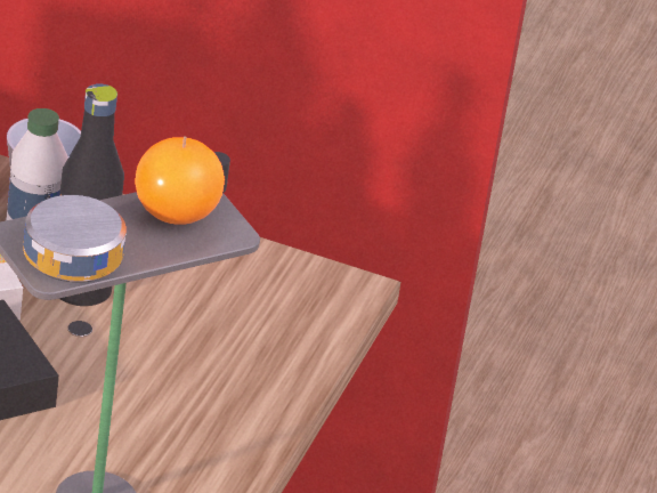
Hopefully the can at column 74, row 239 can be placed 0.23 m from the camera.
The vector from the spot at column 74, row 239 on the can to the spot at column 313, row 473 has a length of 1.19 m.
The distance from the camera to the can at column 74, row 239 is 2.89 m.
